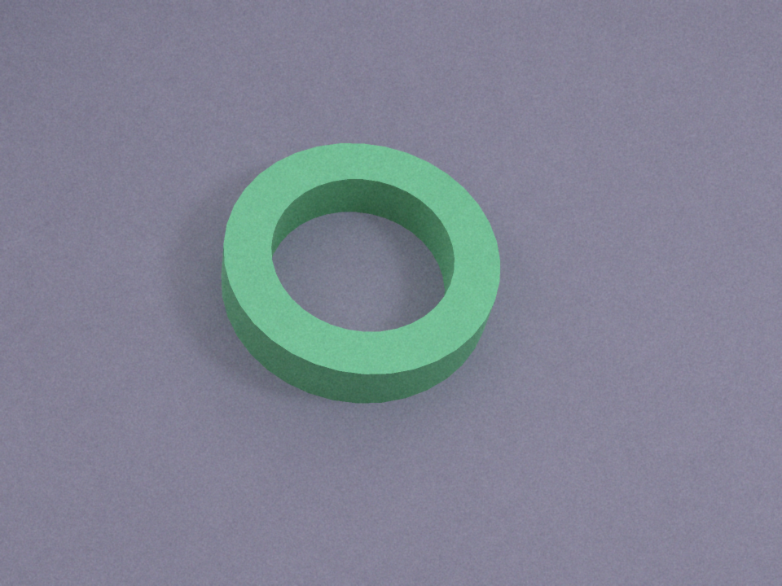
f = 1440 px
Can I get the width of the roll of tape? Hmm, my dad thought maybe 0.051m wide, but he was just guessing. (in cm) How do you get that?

Depth ≈ 58.7 cm
Opposite edges: (225, 235), (490, 311)
Size in pixels = √((490 - 225)² + (311 - 235)²) = 276 px
True size = depth · size in pixels / focal length = 58.7 · 276 / 1440 = 11.3 cm
